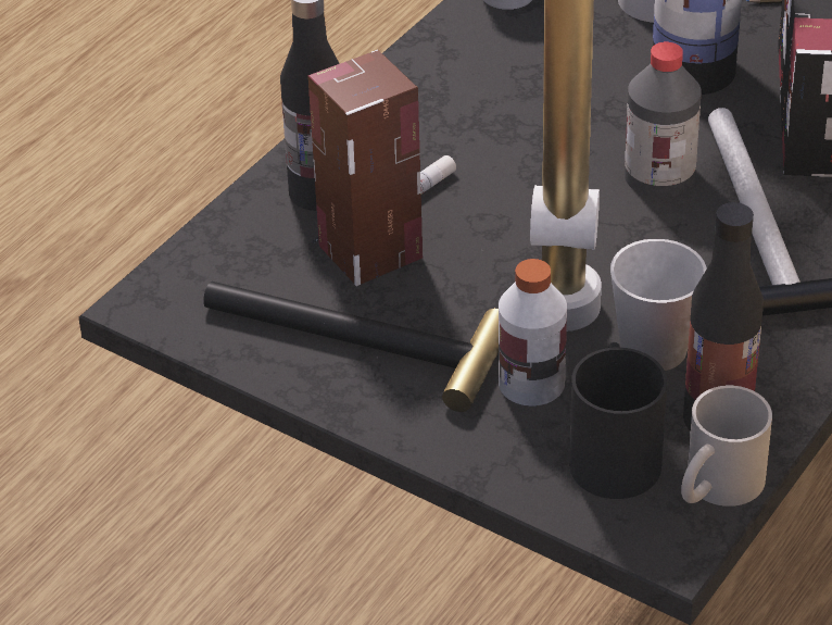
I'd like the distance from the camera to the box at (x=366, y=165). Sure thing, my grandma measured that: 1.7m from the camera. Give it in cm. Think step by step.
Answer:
Distance from the camera ≈ 170.0 cm (given)
There's nothing to calculate: the depth is 170.0 cm.
